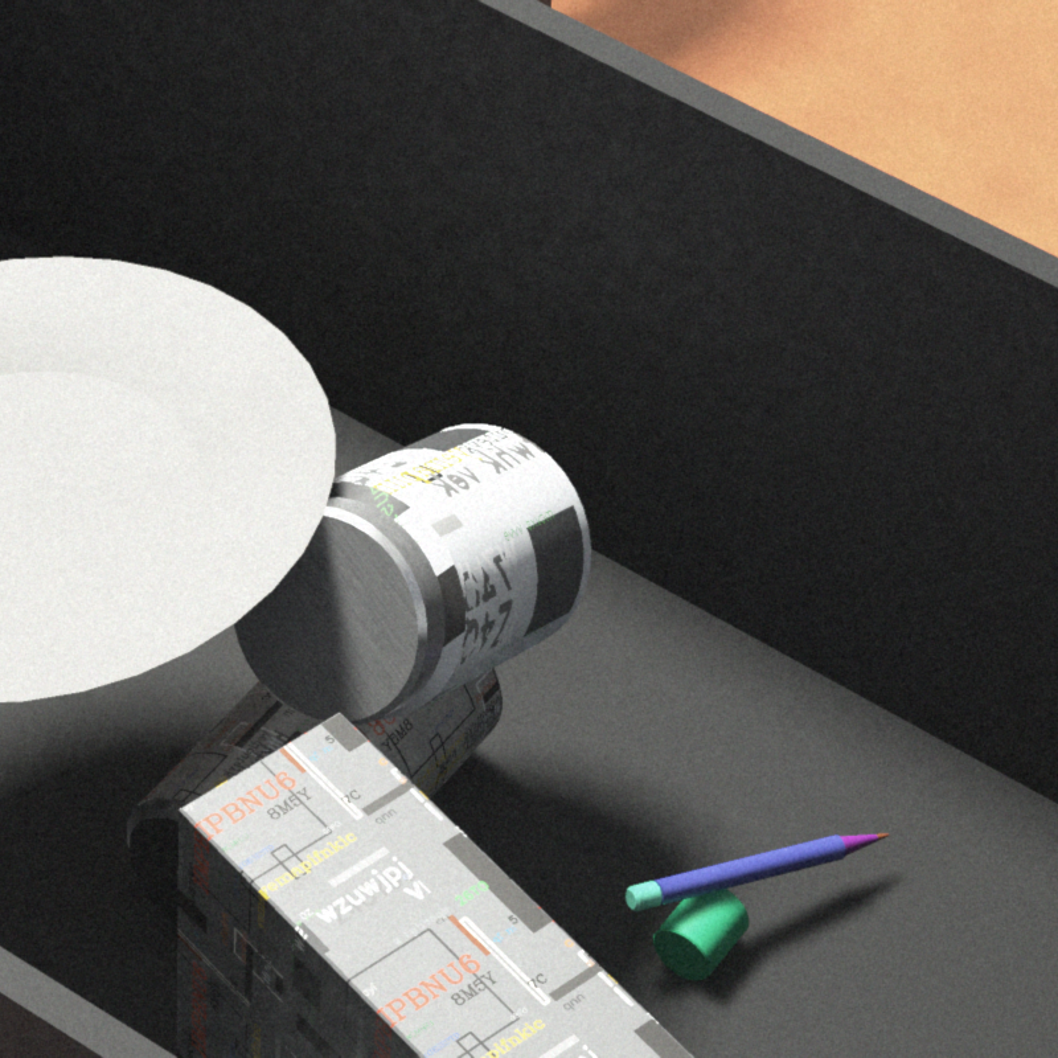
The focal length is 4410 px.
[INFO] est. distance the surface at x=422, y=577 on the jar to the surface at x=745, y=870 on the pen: 17 cm
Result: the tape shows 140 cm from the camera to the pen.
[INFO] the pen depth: 140 cm
